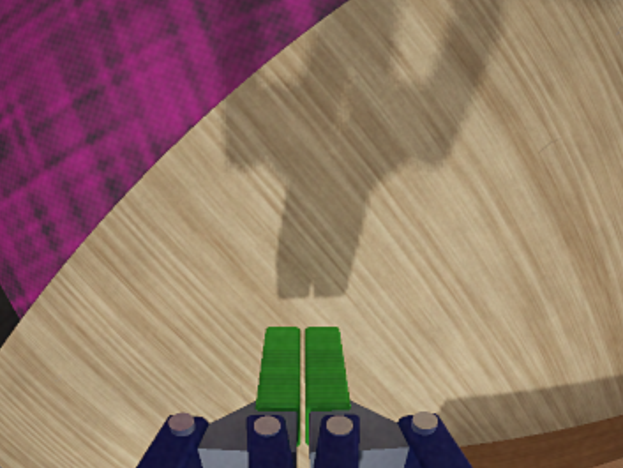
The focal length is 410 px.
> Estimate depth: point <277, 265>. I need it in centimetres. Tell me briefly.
Along the camera's viewing axis, point <277, 265> is 10.6 cm out.
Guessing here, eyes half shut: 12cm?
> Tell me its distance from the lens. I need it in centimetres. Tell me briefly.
The z-distance from the camera to point <277, 265> is 10.6 cm.
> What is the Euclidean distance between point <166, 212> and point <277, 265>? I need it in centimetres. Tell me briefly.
The segment joining point <166, 212> and point <277, 265> has a length of 3.2 cm.
